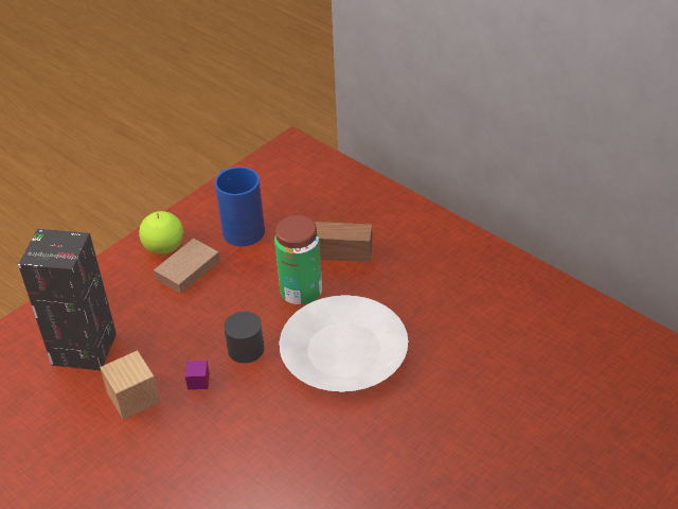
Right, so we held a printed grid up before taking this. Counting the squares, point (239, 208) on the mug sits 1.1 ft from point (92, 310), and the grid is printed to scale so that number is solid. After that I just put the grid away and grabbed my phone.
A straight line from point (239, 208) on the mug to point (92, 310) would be 1.1 ft long.
